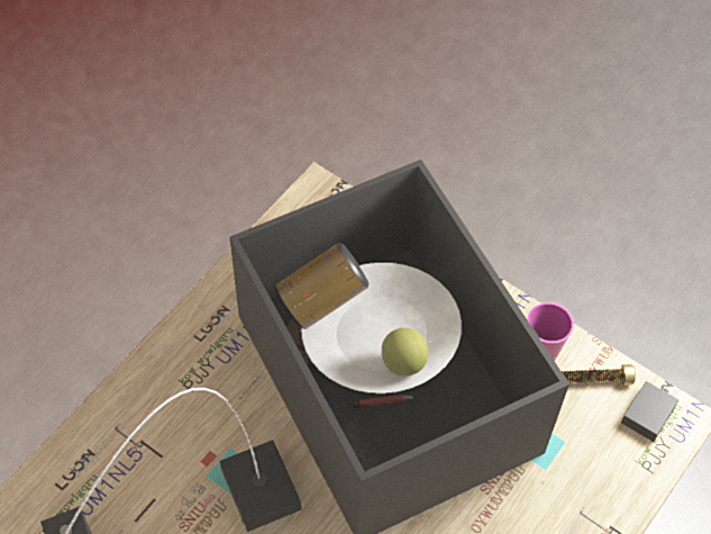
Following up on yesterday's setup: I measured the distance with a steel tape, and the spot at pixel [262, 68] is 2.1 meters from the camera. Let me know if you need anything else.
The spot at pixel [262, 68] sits 2.1 meters from the camera.
